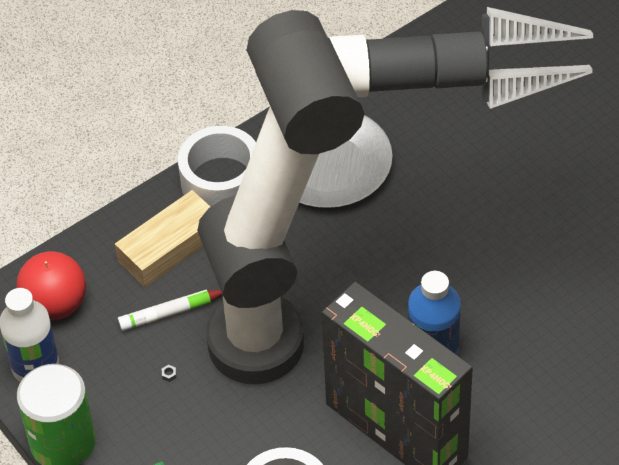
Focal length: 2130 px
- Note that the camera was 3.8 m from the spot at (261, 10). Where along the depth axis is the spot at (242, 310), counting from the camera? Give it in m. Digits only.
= 2.35
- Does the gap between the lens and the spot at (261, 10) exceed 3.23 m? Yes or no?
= Yes.
